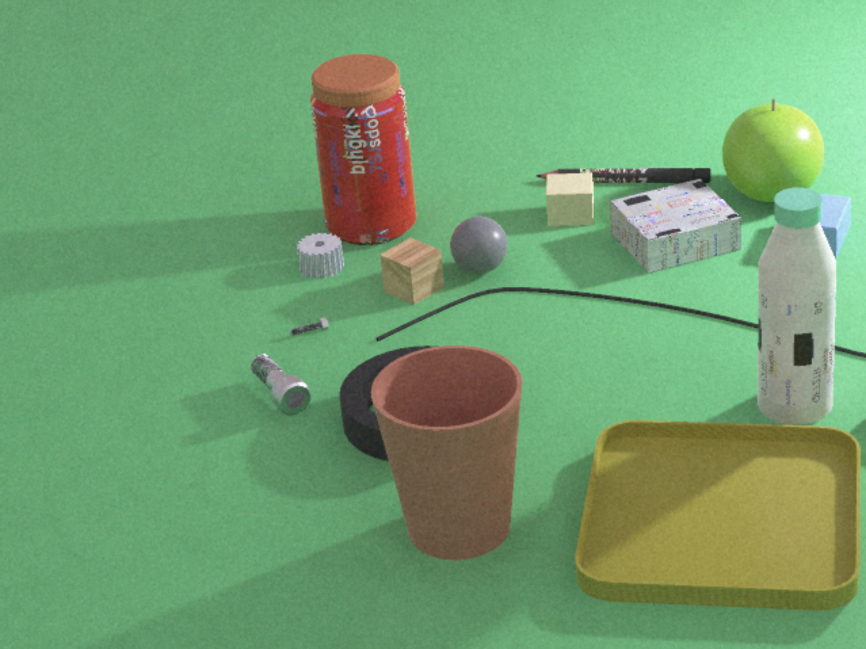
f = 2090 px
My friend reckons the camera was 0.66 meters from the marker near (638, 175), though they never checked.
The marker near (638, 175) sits 1.66 meters from the camera.
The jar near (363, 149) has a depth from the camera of 1.55 meters.
